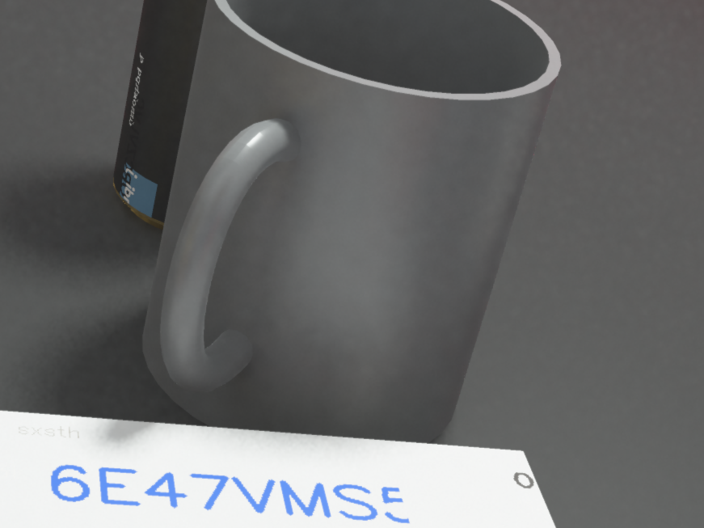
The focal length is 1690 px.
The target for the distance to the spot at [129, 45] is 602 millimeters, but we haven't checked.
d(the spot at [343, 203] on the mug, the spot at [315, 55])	84 millimeters.
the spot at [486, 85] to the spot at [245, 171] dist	106 millimeters.
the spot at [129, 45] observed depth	635 millimeters.
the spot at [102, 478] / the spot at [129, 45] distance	298 millimeters.
